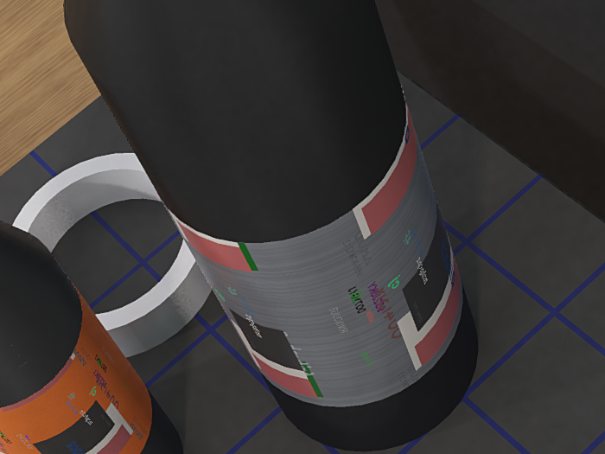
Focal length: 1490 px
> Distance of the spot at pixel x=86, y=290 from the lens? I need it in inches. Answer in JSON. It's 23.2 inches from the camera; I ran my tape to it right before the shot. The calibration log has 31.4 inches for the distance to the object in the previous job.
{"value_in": 23.2}
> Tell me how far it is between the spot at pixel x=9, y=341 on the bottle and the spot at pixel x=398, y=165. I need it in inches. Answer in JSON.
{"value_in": 4.8}
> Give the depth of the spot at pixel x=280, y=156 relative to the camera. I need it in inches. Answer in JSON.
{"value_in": 15}
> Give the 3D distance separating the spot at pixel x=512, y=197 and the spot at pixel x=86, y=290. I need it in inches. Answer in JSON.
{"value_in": 6.7}
